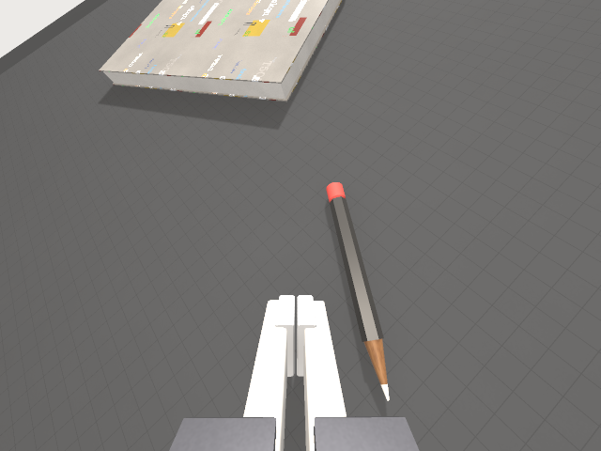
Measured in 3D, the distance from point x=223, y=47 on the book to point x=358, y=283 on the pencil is 0.217 m.
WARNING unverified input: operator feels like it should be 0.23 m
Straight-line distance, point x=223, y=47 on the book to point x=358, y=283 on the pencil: 0.217 m.
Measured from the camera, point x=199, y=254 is 0.147 m away.
